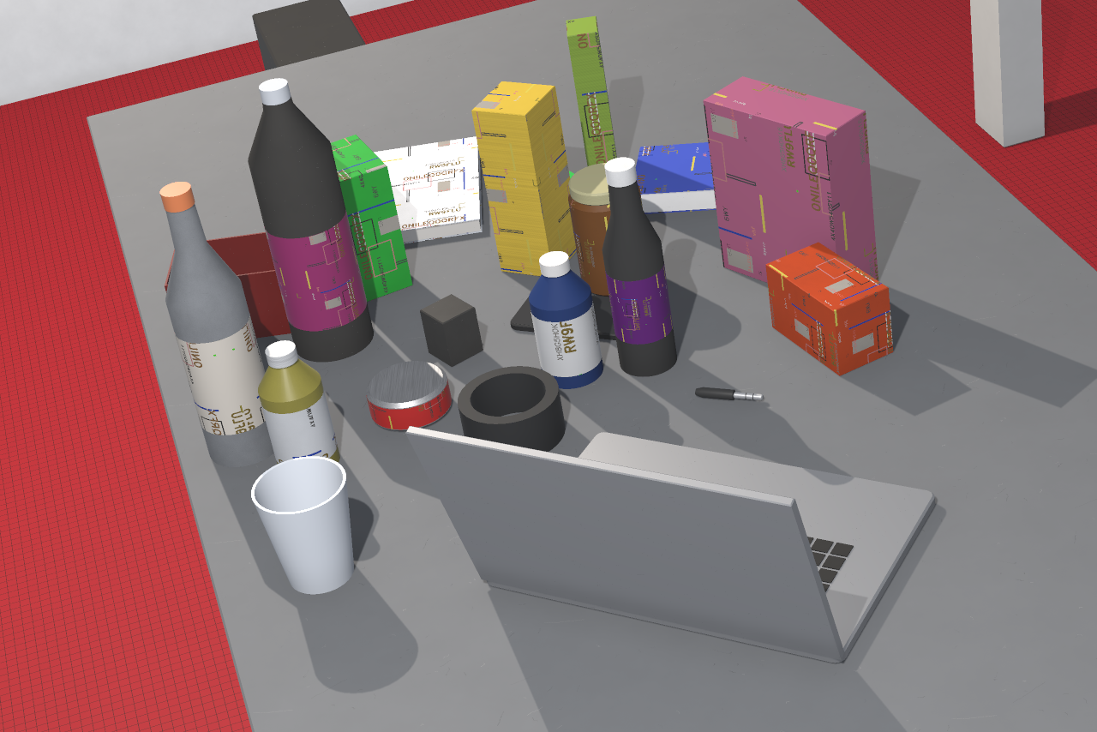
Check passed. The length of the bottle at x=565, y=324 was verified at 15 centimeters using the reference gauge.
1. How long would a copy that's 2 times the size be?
That would be 30 centimeters.
